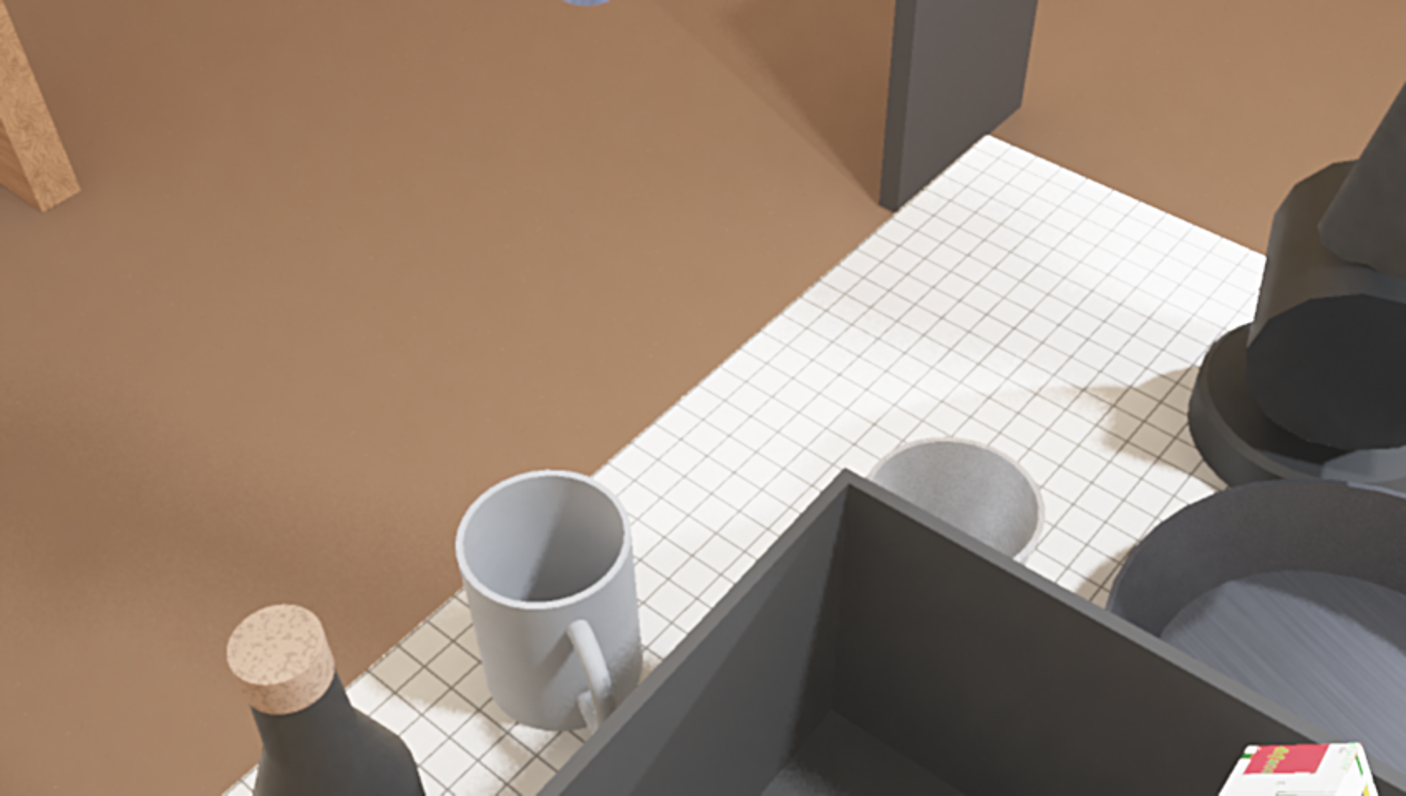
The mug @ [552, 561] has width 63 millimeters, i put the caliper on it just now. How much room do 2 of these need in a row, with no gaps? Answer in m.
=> 0.126
